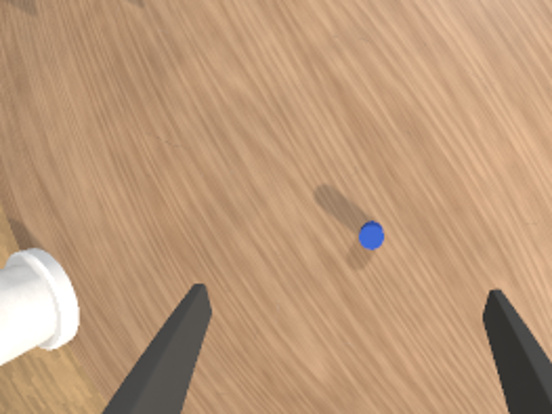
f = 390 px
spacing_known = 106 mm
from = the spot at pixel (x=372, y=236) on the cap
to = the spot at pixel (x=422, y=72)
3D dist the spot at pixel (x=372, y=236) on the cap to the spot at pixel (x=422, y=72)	106 mm
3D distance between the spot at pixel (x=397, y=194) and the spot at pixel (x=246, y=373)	169 mm
